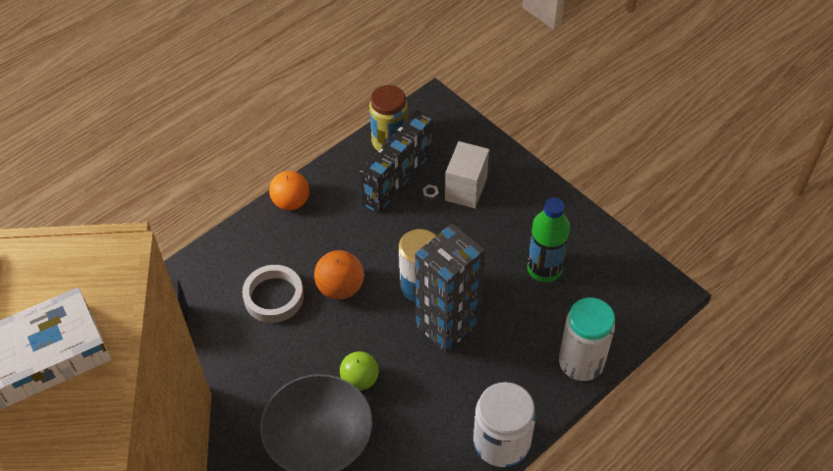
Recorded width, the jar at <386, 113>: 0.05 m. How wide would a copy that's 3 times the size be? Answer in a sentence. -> That would be 0.15 m.
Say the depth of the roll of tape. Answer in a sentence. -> That's 1.42 m.
